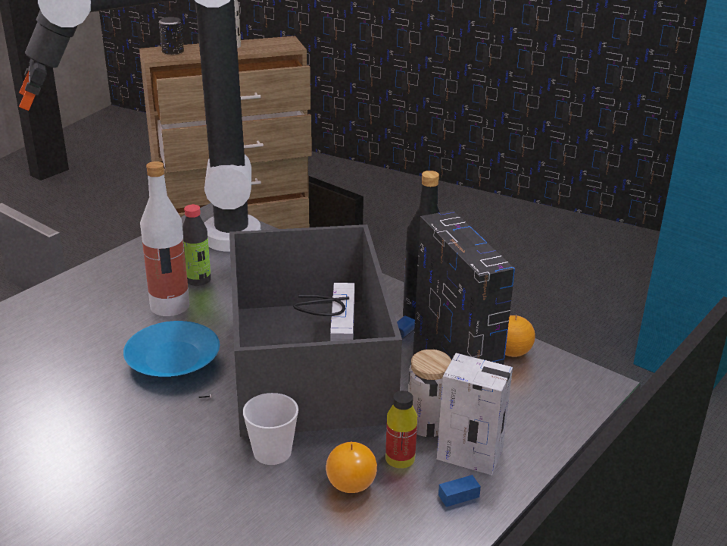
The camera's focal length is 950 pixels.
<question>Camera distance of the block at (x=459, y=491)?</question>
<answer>About 4.6 ft.</answer>
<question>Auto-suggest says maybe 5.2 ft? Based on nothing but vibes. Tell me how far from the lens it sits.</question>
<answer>About 4.6 ft.</answer>
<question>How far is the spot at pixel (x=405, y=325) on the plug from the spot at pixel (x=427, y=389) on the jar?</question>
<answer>About 1 ft.</answer>
